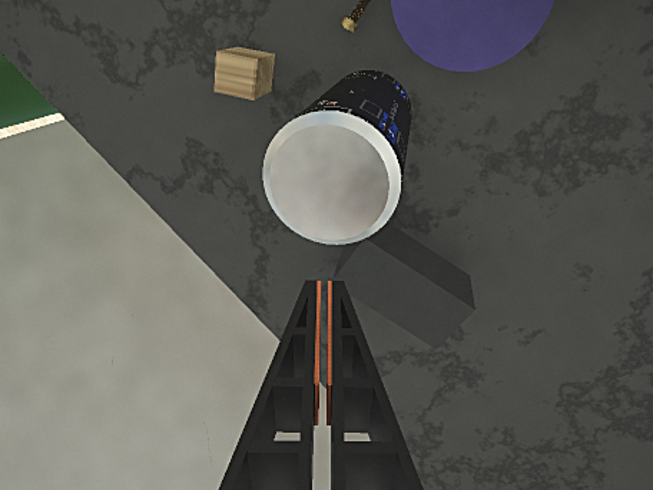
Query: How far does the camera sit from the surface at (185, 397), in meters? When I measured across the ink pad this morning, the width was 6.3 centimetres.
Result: 0.708 metres
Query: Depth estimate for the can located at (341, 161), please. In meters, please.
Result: 0.168 metres
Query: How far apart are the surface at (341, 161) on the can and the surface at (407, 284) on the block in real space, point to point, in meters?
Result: 0.142 metres
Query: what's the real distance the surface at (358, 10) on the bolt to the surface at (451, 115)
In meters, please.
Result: 0.082 metres
